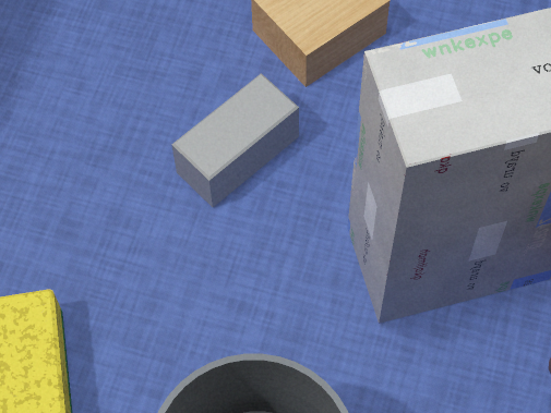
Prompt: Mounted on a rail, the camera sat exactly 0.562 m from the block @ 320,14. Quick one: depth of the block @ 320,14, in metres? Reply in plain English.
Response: I'll go with the given 0.562 m.

